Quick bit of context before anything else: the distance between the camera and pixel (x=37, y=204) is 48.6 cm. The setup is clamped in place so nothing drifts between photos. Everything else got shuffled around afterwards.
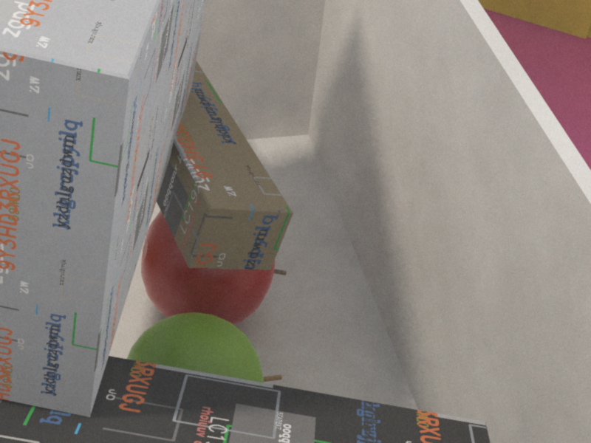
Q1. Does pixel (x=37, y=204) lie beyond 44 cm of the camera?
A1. yes

